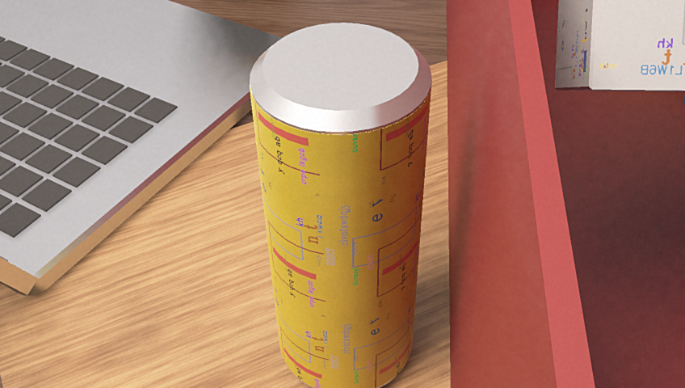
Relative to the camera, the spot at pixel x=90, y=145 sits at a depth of 395 mm.
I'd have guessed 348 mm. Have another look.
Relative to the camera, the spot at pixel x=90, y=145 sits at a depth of 395 mm.
